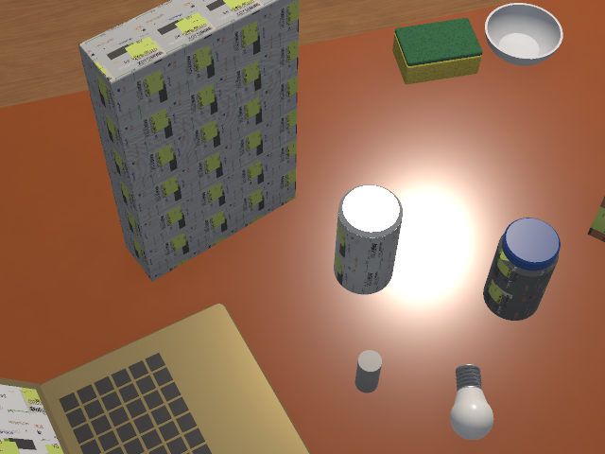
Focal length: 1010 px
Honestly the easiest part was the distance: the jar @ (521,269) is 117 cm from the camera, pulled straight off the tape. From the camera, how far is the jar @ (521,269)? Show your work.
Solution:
Distance from the camera ≈ 117.0 cm (your figure)
Answer: 117.0 cm
